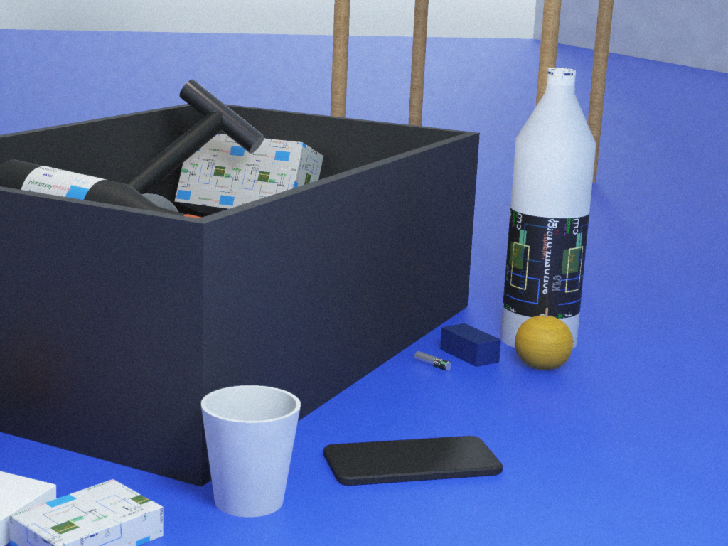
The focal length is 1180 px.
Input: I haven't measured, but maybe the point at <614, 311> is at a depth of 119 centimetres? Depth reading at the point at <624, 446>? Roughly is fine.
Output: 108 centimetres
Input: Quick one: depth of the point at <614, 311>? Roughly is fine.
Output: 149 centimetres
